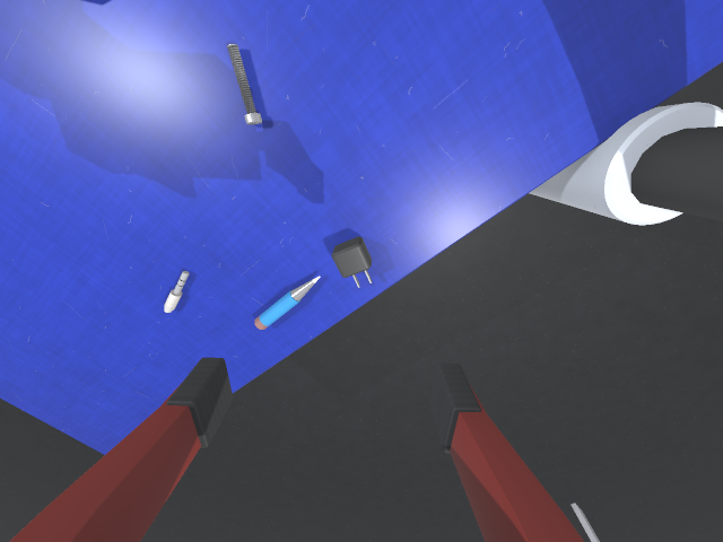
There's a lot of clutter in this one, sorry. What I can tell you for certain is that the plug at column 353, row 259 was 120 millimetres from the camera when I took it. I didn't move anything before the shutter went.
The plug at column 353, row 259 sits 120 millimetres from the camera.
